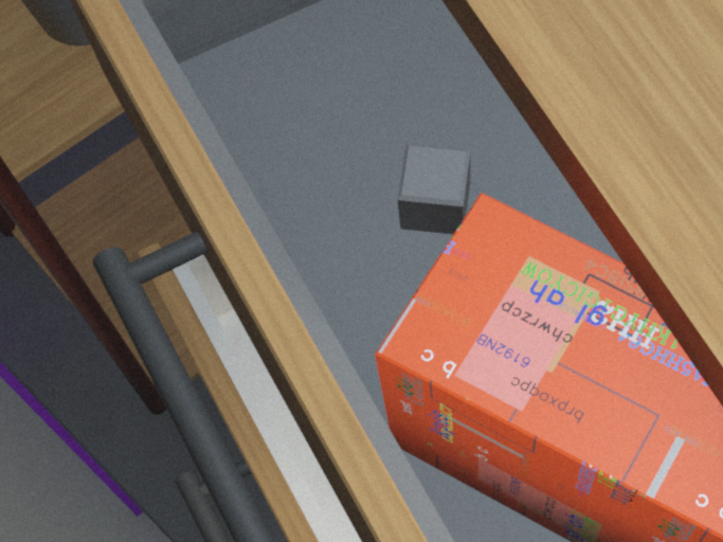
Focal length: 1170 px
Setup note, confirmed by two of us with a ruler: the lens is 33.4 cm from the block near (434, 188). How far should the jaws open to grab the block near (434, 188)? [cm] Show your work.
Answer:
Distance from the camera ≈ 33.4 cm (your figure)
Opposite edges: (399, 186), (468, 193)
Apparent span = √((468 − 399)² + (193 − 186)²) = 69 px
Physical span = distance from the camera × apparent span ÷ focal length = 33.4 × 69 ÷ 1170 = 2.0 cm
